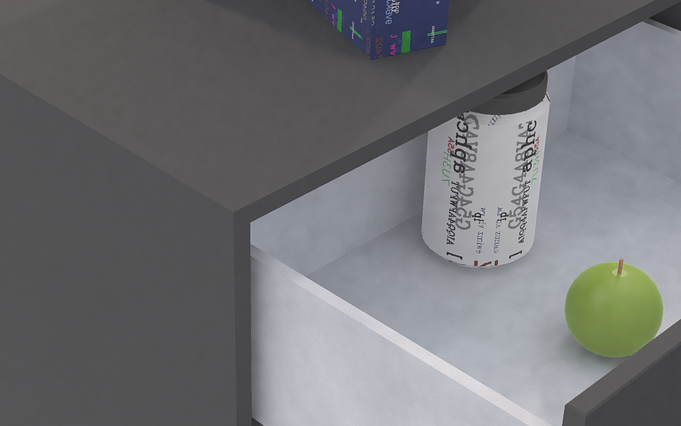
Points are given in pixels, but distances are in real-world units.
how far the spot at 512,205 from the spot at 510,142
About 49 millimetres
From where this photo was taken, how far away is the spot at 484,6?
About 1020 millimetres
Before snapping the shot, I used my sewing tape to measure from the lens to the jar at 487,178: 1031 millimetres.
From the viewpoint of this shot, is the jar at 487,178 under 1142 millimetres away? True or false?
True
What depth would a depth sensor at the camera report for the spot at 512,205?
About 1047 millimetres
